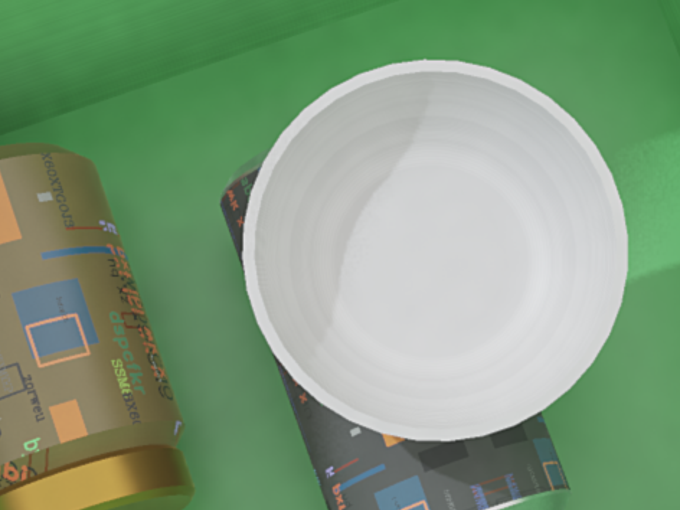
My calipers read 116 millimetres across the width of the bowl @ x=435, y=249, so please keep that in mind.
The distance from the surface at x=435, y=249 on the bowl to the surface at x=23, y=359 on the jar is 132 millimetres.
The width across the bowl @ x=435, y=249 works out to 116 millimetres.
